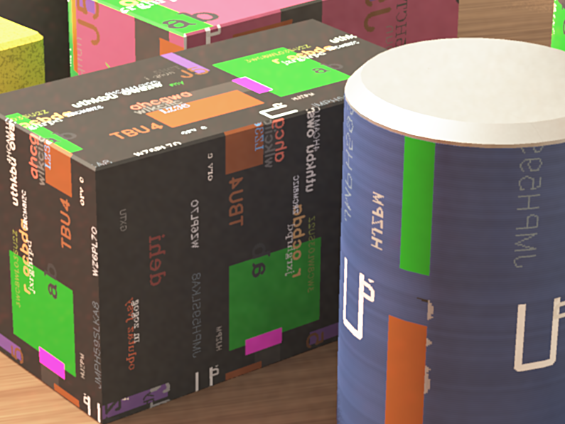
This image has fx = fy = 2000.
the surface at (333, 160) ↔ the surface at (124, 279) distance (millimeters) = 78
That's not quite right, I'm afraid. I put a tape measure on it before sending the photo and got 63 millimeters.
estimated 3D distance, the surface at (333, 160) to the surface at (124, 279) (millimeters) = 63
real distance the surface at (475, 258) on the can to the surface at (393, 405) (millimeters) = 42
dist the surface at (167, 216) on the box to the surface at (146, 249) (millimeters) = 9
